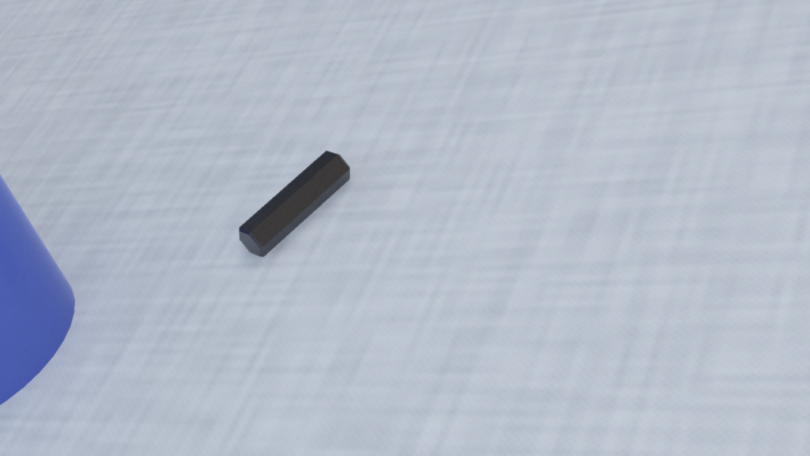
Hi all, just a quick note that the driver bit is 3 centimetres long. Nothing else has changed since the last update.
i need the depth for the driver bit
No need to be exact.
33 centimetres from the camera.

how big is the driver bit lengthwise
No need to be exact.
It's 3 centimetres long.

